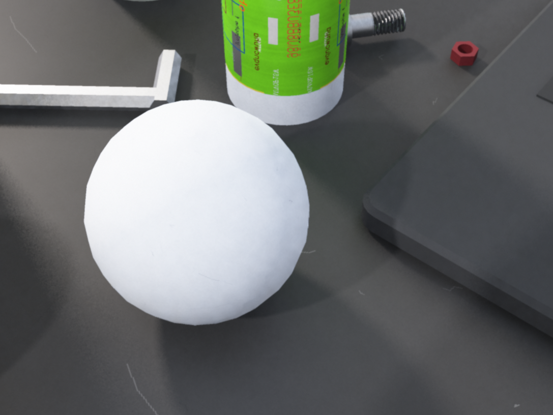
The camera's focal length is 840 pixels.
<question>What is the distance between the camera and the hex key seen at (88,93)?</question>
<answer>around 32.5 cm</answer>
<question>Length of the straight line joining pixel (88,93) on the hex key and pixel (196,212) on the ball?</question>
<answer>around 12.6 cm</answer>
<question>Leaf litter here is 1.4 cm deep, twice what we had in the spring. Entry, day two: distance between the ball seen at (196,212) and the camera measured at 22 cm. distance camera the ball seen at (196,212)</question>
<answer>22 cm</answer>
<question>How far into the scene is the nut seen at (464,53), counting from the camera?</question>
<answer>around 34.5 cm</answer>
